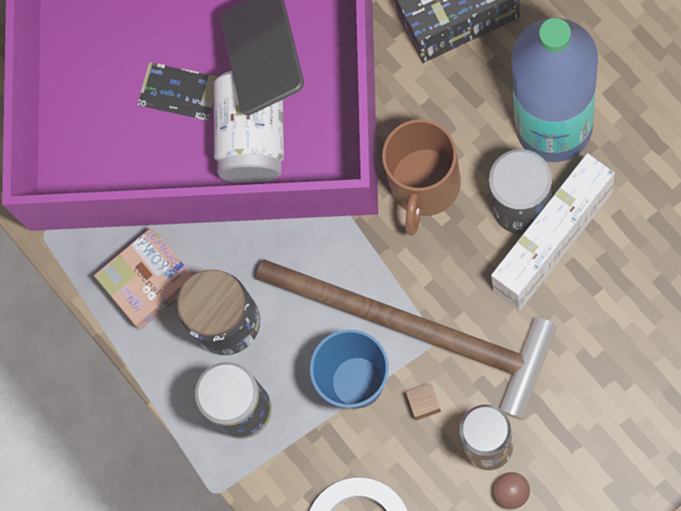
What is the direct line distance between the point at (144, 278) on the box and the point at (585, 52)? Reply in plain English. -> A straight line from the point at (144, 278) on the box to the point at (585, 52) would be 0.57 m long.
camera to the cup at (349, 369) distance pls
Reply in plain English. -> Along the camera's viewing axis, the cup at (349, 369) is 2.2 m out.
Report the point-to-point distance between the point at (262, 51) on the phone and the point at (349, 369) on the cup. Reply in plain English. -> A straight line from the point at (262, 51) on the phone to the point at (349, 369) on the cup would be 0.36 m long.
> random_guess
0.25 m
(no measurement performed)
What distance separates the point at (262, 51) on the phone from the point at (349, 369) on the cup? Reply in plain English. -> As the crow flies, the point at (262, 51) on the phone to the point at (349, 369) on the cup is 0.36 m.
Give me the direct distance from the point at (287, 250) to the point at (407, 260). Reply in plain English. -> The vector from the point at (287, 250) to the point at (407, 260) has a length of 0.14 m.
